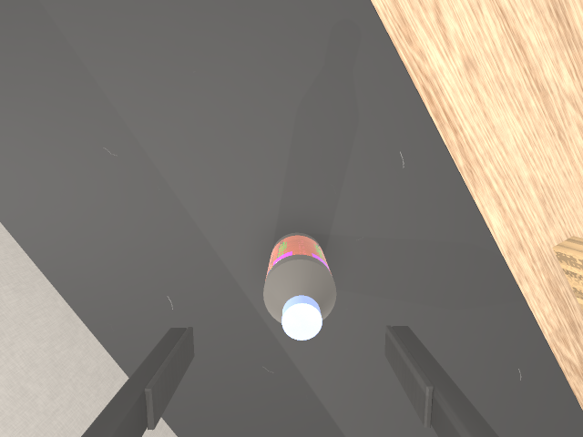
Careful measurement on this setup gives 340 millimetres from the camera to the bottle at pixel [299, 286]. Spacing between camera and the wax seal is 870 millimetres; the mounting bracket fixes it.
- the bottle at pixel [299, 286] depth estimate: 340 millimetres
